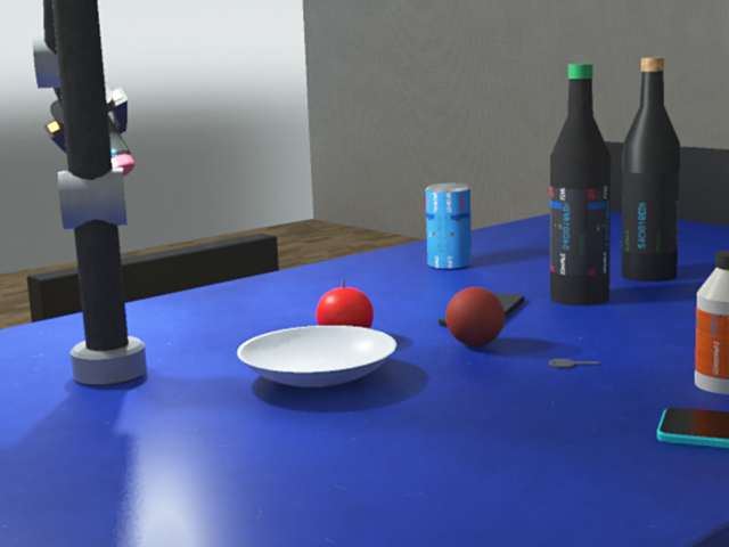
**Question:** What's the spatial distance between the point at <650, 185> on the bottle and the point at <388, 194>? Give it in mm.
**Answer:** 4630 mm.

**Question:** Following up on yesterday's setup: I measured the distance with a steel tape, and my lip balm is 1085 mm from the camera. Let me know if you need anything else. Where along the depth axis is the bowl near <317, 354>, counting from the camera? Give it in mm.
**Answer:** 1203 mm.

